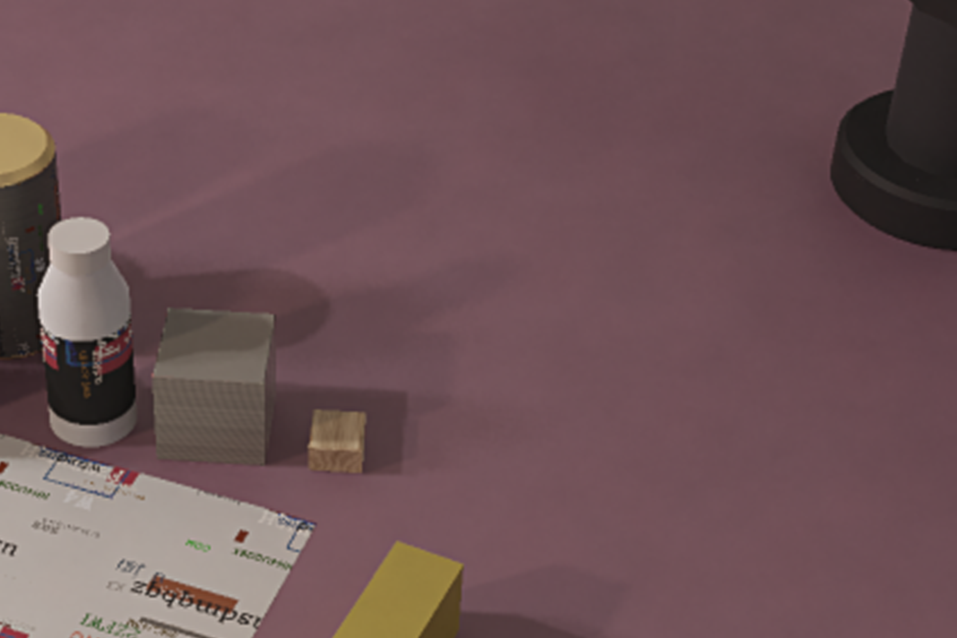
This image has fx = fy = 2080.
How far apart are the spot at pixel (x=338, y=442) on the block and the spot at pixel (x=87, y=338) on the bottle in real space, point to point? 5.5 inches.
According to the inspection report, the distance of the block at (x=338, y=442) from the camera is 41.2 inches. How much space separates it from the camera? 41.2 inches.
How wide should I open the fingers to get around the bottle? 1.7 inches.
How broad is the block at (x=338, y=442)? 1.1 inches.
